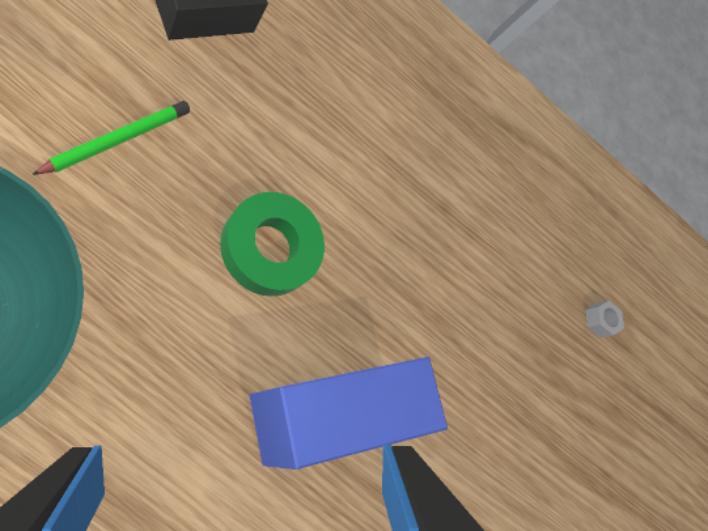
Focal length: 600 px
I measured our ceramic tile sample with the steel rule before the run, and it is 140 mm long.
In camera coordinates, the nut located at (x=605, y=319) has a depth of 546 mm.
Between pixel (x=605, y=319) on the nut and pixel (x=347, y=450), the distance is 303 mm.
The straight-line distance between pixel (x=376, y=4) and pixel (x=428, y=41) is 57 mm.
